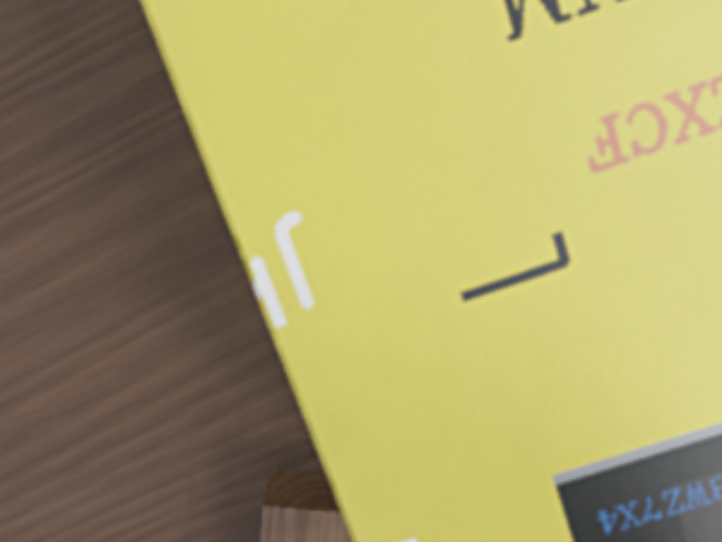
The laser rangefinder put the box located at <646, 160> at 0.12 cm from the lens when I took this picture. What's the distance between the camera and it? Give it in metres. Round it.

About 0.12 metres, going by the photo. Is 0.12 cm a typo?

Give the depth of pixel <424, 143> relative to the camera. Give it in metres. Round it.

0.12 metres

